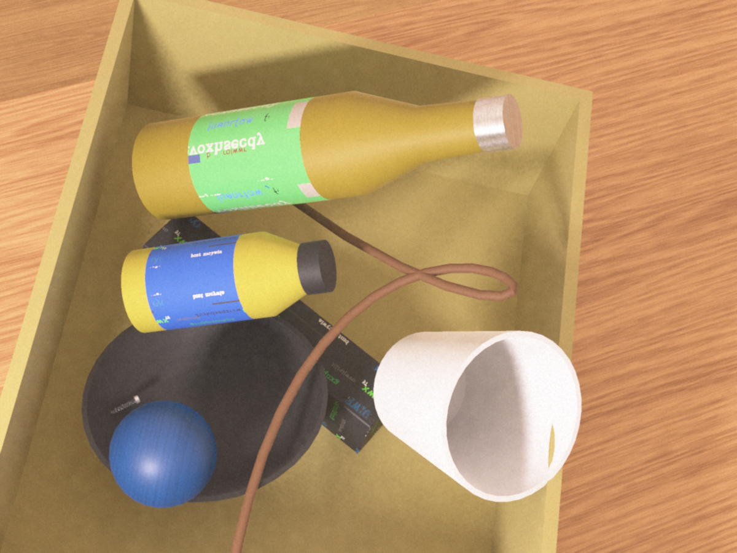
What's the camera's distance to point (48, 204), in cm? 94 cm.
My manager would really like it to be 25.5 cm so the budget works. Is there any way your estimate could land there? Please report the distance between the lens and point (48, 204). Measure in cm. 94 cm.
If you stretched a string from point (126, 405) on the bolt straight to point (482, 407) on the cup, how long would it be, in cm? 20.7 cm.
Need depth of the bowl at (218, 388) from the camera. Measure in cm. 86.5 cm.
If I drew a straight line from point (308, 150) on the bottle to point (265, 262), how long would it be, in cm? 6.8 cm.
